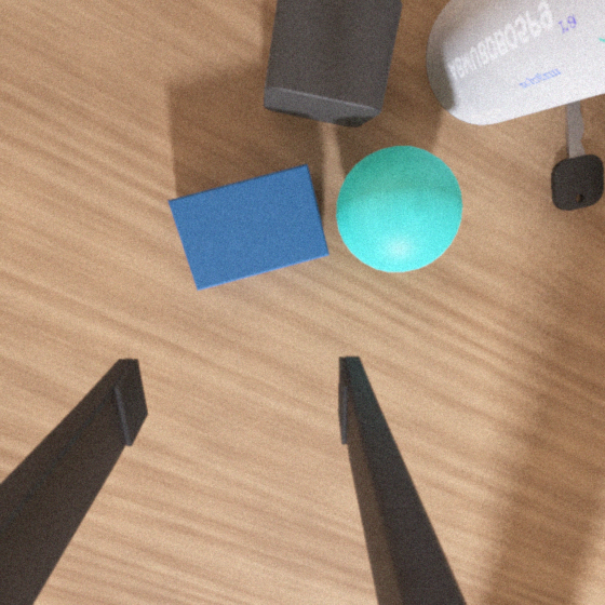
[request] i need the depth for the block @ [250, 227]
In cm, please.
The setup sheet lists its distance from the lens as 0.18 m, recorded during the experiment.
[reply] 18 cm.
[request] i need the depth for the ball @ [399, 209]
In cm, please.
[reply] 15.6 cm.
